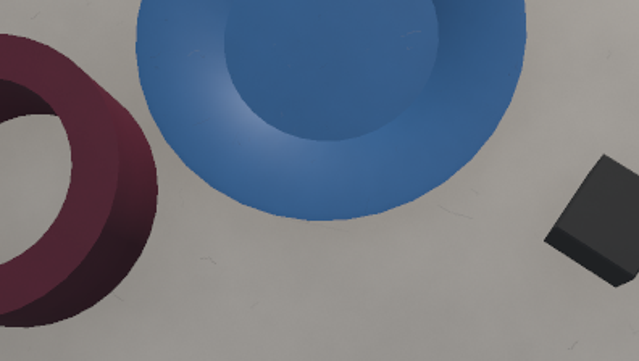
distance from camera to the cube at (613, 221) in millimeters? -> approx. 317 millimetres
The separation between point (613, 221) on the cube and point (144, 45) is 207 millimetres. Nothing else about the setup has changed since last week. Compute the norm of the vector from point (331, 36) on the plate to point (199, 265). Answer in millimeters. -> approx. 114 millimetres
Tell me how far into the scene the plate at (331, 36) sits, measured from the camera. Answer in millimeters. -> approx. 379 millimetres
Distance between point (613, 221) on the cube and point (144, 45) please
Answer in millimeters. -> 207 millimetres
